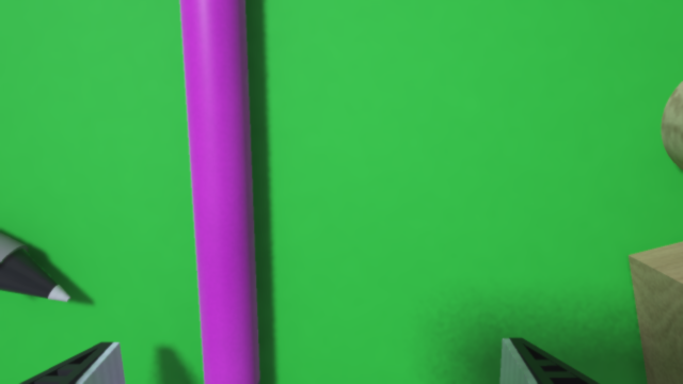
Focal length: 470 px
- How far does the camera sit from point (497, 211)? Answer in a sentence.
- The z-distance from the camera to point (497, 211) is 11.3 centimeters.
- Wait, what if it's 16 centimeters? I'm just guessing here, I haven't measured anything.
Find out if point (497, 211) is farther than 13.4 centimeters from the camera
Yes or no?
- No.
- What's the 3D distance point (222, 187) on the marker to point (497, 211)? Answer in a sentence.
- Taking depth into account, point (222, 187) on the marker and point (497, 211) are 6.5 centimeters apart.
